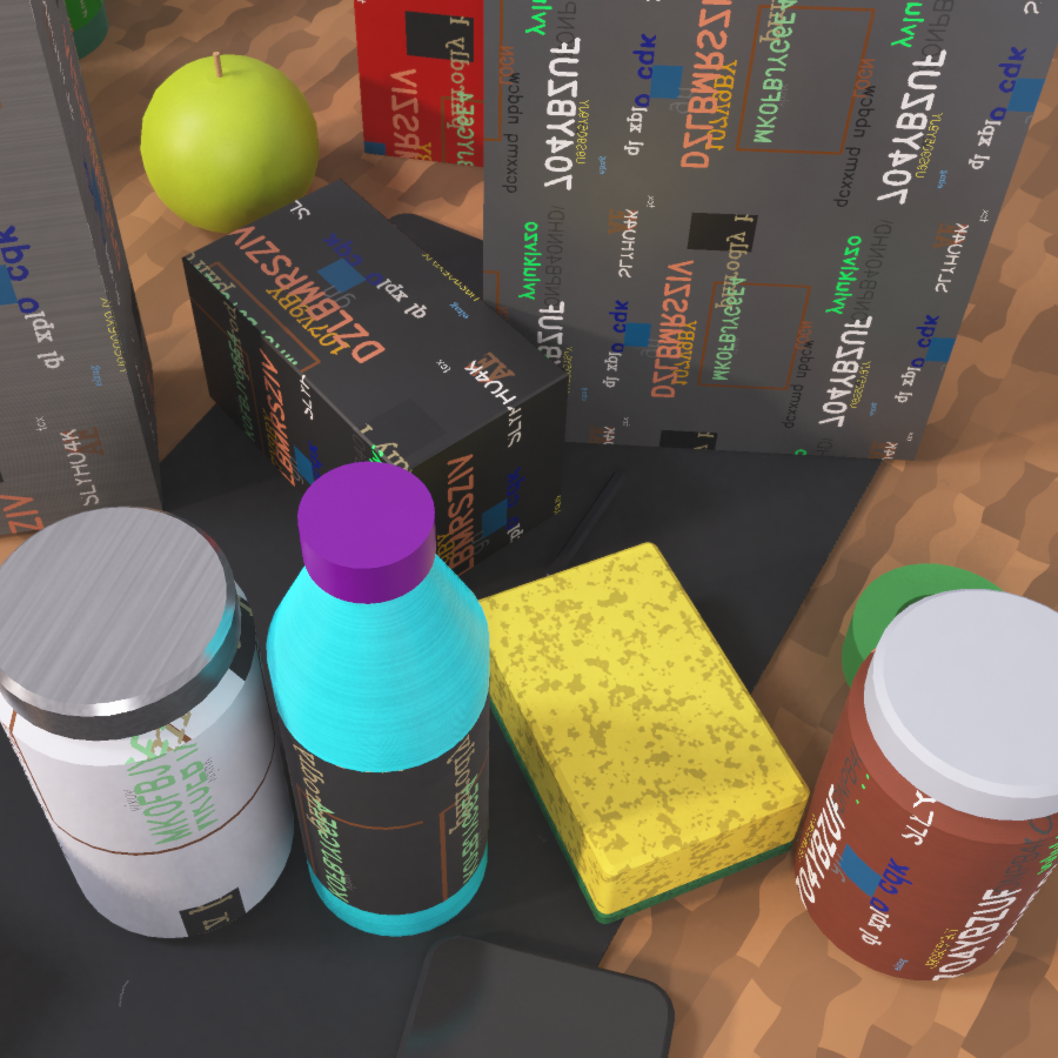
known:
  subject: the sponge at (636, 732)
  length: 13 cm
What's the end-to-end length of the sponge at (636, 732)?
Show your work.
Real size ~ 13.0 cm (given)
Answer: 13.0 cm
